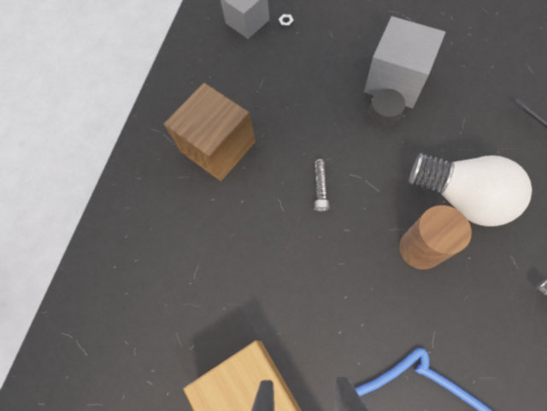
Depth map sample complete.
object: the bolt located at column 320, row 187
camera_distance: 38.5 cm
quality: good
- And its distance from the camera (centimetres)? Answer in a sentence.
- It's 38.5 cm.
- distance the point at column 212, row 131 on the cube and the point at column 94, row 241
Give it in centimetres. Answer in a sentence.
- It comes to 16.7 cm.
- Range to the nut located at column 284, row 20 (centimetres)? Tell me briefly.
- Depth: 47.2 cm.
